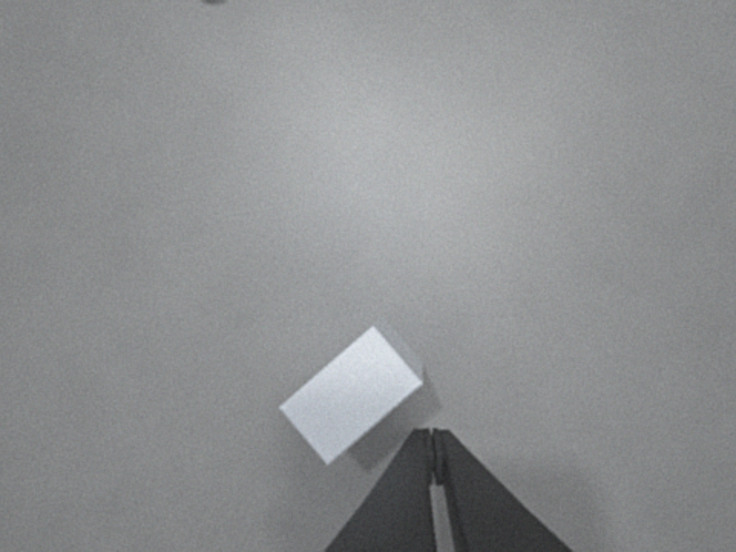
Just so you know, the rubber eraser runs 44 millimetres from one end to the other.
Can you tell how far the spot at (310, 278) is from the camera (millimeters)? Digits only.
172

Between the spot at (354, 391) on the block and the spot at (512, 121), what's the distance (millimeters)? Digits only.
134

